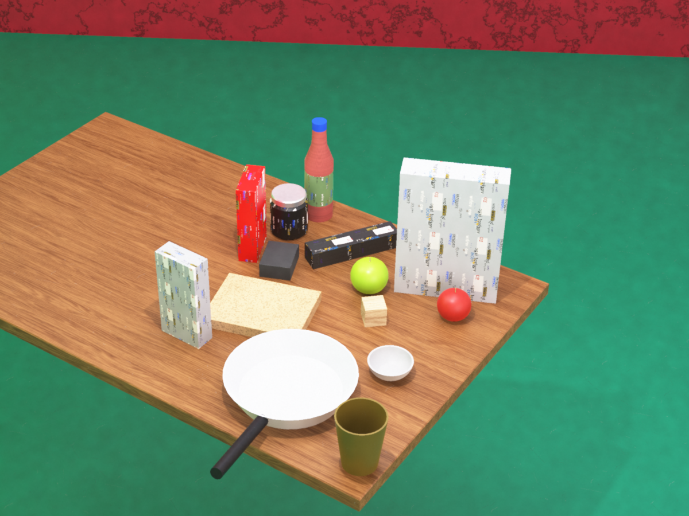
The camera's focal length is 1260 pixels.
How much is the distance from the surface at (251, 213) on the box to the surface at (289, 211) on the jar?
0.11 meters
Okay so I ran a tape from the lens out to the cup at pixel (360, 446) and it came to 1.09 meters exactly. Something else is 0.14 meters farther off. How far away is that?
1.23 meters
